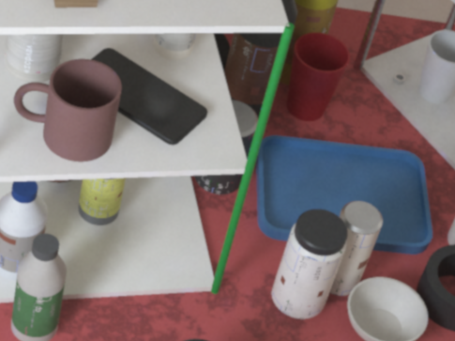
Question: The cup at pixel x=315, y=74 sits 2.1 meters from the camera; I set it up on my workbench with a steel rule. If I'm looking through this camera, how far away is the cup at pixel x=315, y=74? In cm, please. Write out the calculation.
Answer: Distance ≈ 210.0 cm (as stated)
There's nothing to calculate: the depth is 210.0 cm.
